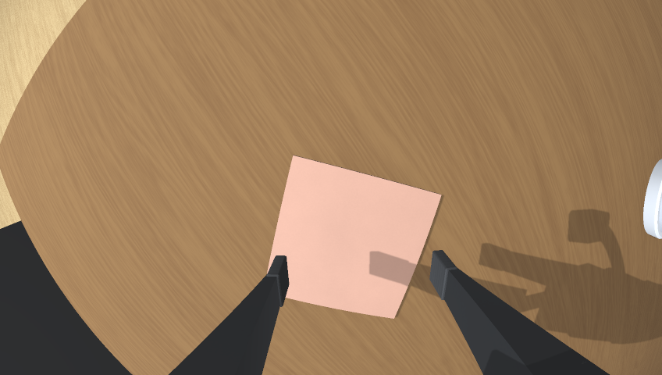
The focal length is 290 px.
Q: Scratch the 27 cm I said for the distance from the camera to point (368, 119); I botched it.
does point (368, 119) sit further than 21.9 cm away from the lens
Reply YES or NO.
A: NO
